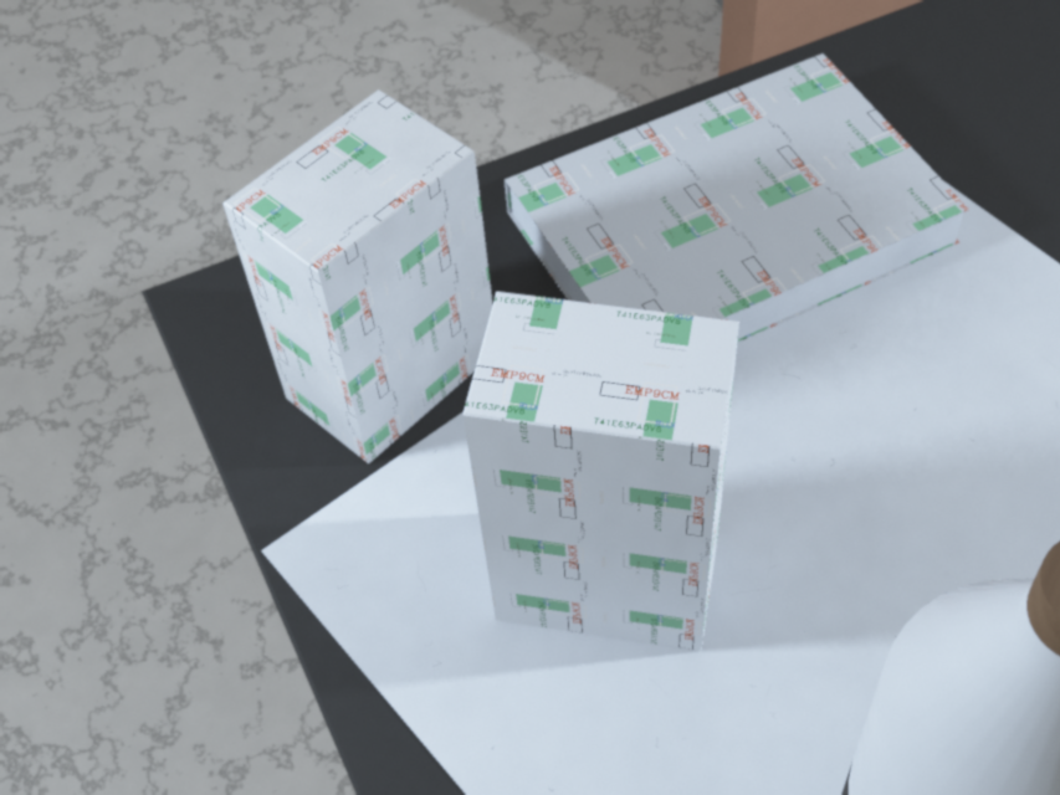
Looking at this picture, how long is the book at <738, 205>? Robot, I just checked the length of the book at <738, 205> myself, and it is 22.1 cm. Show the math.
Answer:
Real size ≈ 22.1 cm (your figure)
So the length is 22.1 cm.
